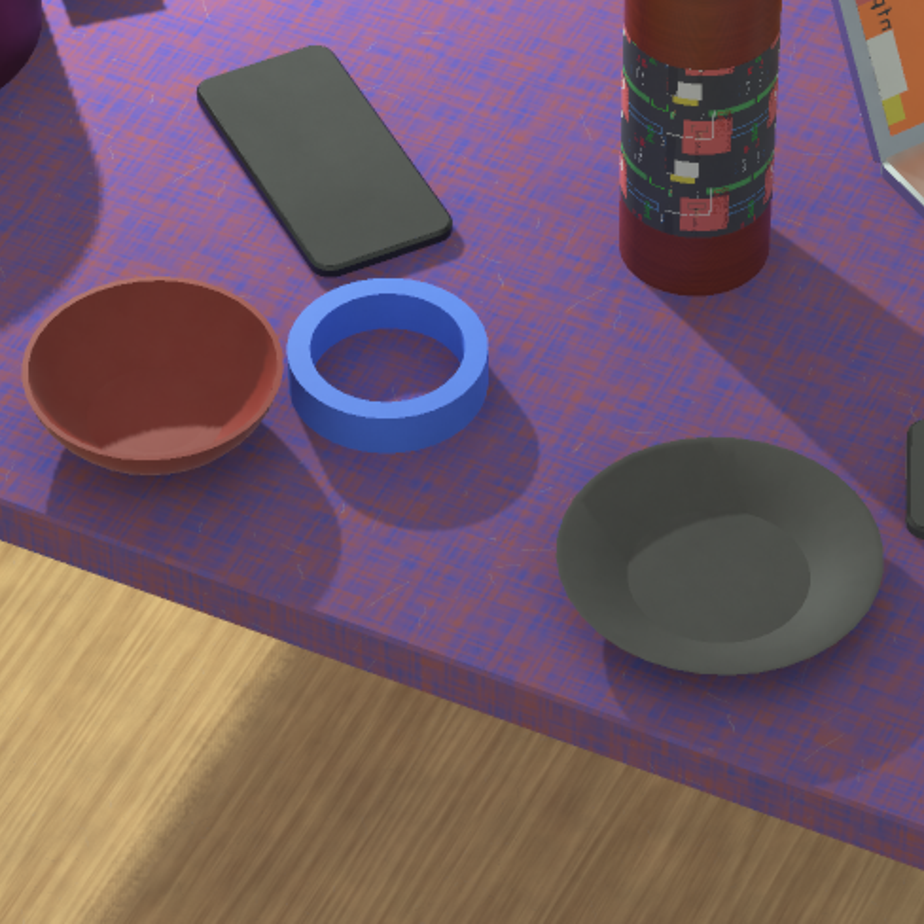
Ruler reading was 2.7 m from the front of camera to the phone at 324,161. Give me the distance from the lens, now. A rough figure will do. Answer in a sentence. Relative to the camera, the phone at 324,161 sits at a depth of 2.7 m.
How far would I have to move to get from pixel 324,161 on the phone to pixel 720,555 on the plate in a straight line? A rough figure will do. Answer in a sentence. Measured point to point, pixel 324,161 on the phone and pixel 720,555 on the plate are 0.3 m apart.
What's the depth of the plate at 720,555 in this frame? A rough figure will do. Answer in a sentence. The distance from the camera to the plate at 720,555 is 2.5 m.
